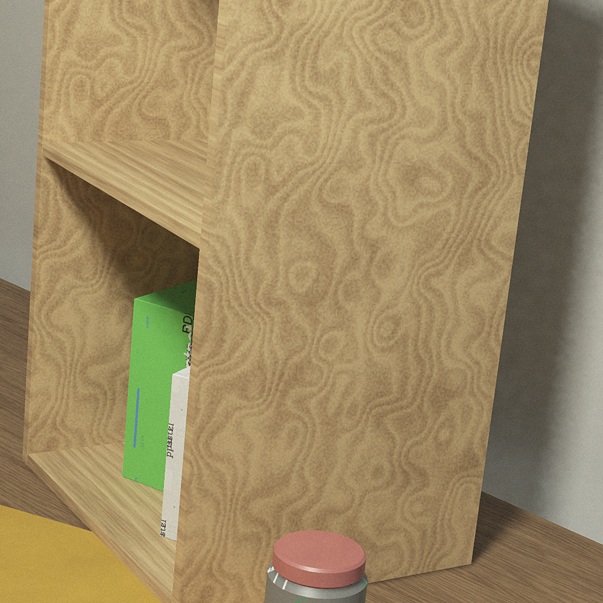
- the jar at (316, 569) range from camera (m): 1.116
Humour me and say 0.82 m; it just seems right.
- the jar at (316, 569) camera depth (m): 1.116
